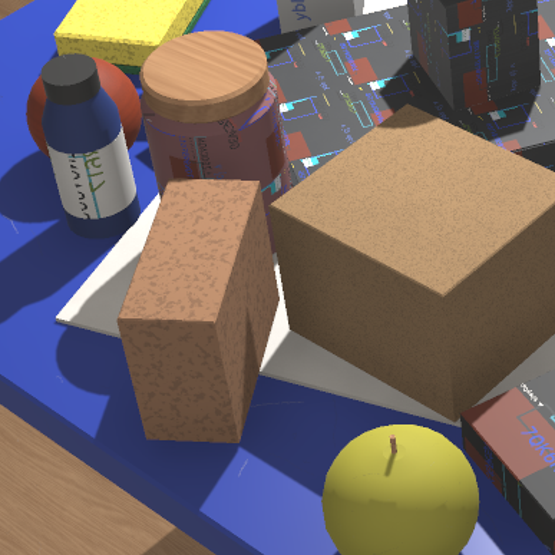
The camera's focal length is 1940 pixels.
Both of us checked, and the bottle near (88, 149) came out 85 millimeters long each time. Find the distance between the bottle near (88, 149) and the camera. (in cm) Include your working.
Actual size = 8.5 cm (your figure)
Edges: (65, 54), (108, 237)
Size in the image = sqrt((108 - 65)**2 + (237 - 54)**2) = 188 px
Depth = focal length * actual size / size in the image = 1940 * 8.5 / 188 = 87.7 cm
